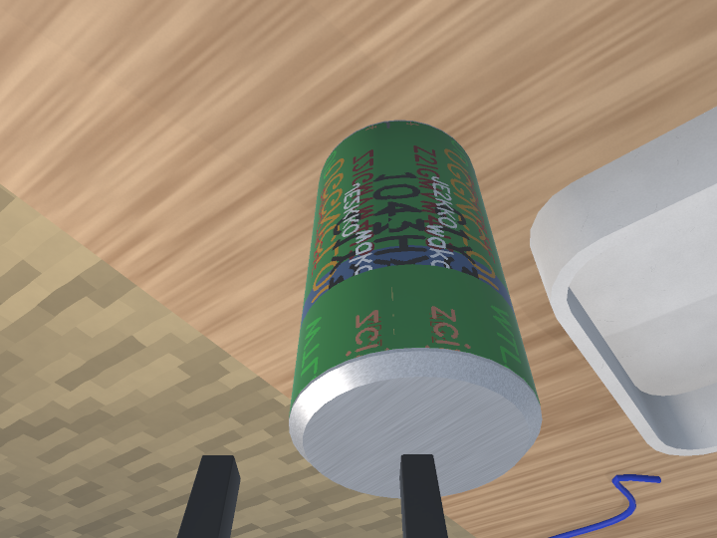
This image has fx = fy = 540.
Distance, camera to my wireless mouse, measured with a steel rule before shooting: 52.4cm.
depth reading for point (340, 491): 193.9cm
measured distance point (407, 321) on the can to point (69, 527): 256.3cm
